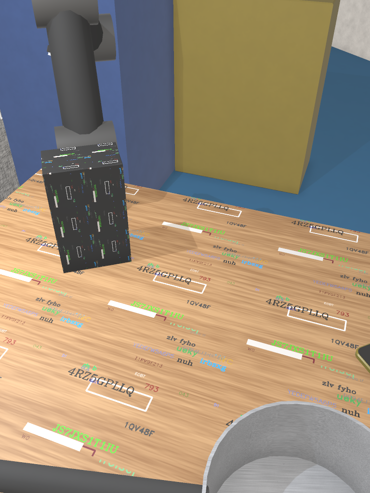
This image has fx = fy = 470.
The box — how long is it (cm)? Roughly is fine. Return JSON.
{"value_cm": 18}
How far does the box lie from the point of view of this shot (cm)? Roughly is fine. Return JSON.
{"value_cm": 64}
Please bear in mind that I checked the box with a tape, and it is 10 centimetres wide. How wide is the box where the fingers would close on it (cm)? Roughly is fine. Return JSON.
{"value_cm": 10}
